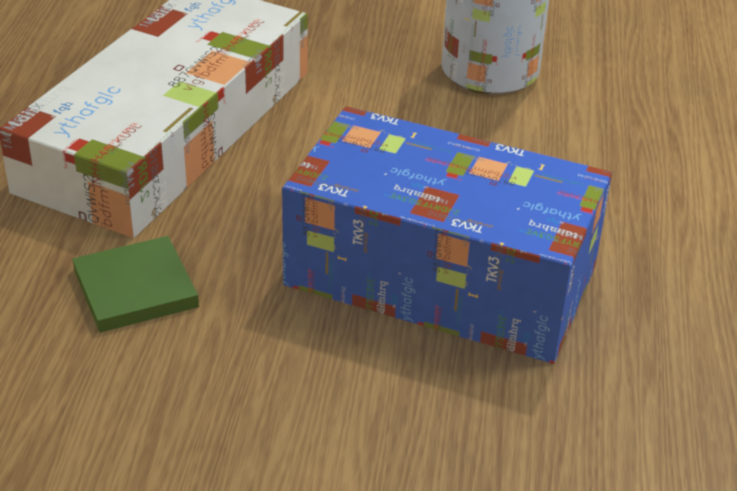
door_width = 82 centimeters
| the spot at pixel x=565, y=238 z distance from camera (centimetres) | 66 |
